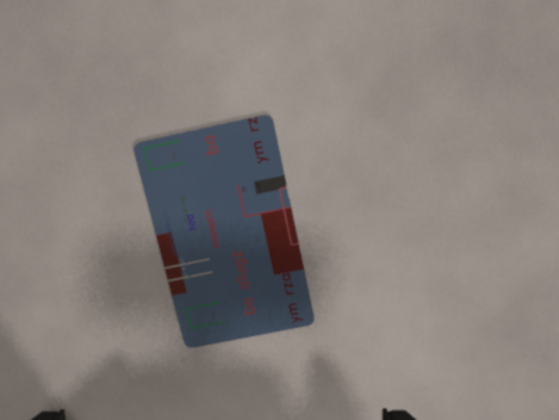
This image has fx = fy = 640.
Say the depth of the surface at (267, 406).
26.8 cm.
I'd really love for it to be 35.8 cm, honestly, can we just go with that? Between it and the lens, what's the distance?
26.8 cm.
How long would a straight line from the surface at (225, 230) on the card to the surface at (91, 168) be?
5.7 cm.
